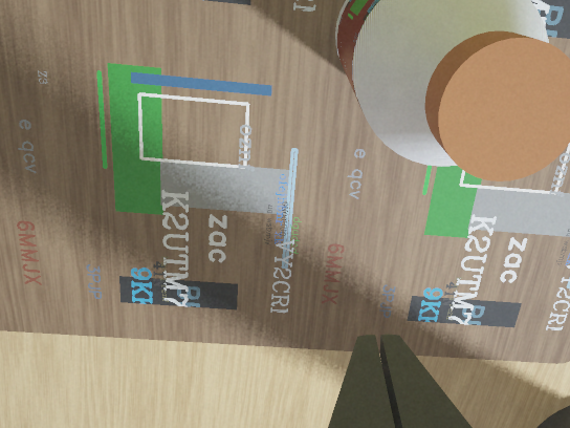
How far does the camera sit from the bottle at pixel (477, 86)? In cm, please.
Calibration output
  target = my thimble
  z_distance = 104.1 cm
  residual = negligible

10.5 cm

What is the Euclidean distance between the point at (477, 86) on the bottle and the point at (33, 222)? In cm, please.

25 cm

